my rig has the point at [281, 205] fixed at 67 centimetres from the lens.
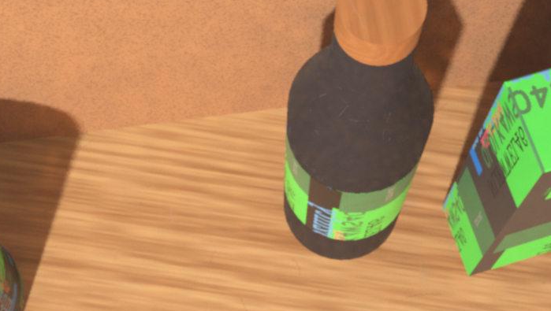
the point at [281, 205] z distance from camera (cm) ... 67
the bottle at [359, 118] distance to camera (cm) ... 48
